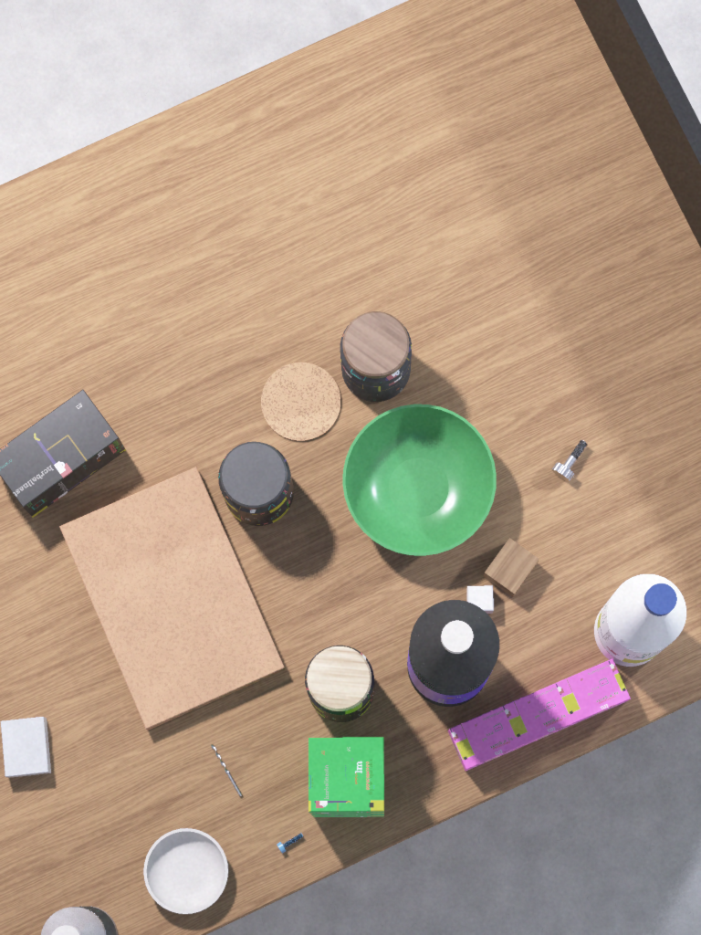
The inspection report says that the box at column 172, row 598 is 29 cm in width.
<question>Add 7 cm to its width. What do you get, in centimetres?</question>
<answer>Going by the figure you gave, it's 36 cm.</answer>
